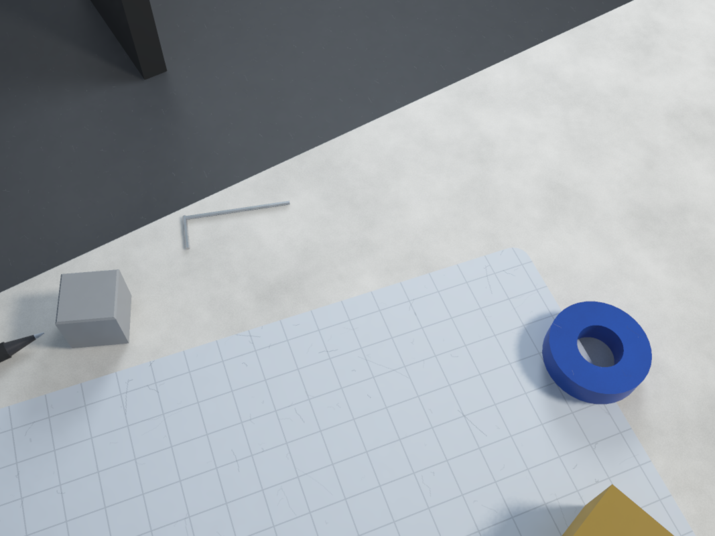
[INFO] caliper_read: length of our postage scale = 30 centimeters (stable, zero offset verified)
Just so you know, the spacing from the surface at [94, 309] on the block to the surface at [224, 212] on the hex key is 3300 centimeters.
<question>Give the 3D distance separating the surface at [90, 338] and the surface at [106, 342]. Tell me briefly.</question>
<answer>~1.2 centimeters</answer>
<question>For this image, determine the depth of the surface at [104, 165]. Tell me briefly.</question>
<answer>I'd say 164.1 centimeters.</answer>
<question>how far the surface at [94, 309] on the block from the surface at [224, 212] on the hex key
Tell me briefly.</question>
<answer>That 3300 centimeters doesn't fit this picture. I'd estimate 13.4 centimeters.</answer>
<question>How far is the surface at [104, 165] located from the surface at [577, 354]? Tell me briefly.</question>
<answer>About 139.9 centimeters, straight-line.</answer>
